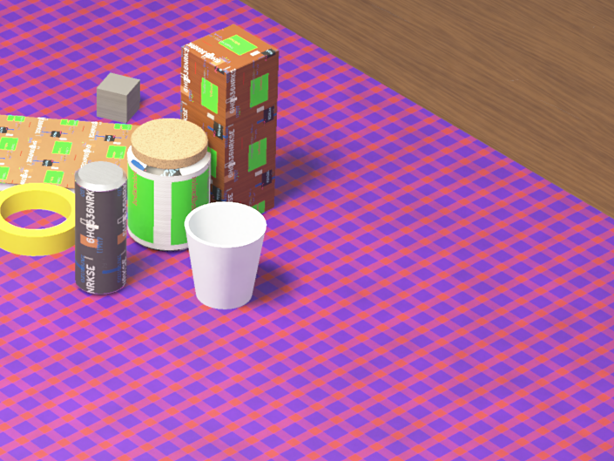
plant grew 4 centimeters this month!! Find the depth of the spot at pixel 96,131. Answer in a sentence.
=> Measured from the camera, the spot at pixel 96,131 is 400 centimeters away.
